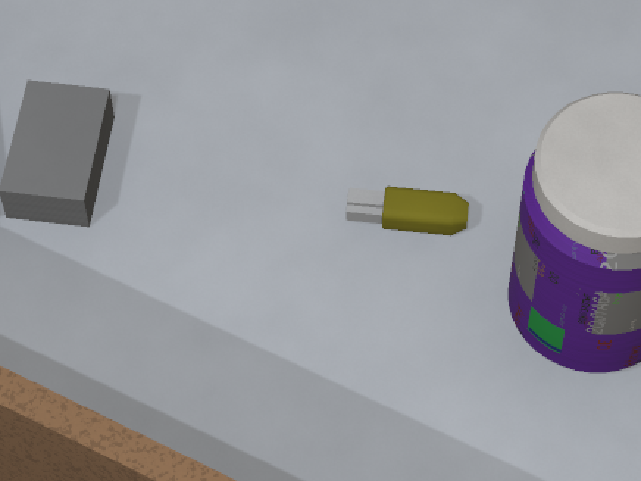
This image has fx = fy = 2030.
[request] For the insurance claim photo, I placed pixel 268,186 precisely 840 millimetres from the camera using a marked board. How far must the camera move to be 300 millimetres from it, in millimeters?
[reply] 540 millimetres
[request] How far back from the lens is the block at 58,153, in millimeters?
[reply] 824 millimetres
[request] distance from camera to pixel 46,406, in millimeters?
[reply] 603 millimetres
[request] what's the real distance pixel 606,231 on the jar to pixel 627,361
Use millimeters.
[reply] 95 millimetres
